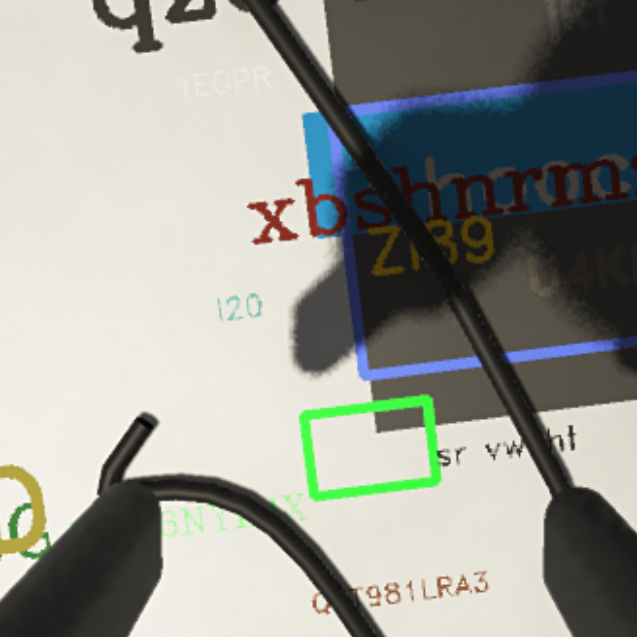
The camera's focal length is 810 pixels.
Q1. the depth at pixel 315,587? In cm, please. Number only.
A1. 22.2

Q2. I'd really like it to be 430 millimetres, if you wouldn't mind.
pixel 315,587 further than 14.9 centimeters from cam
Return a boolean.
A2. True

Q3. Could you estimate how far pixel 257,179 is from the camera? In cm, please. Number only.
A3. 21.2

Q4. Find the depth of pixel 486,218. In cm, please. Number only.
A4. 21.2

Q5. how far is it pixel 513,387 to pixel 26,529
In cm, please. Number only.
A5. 13.6

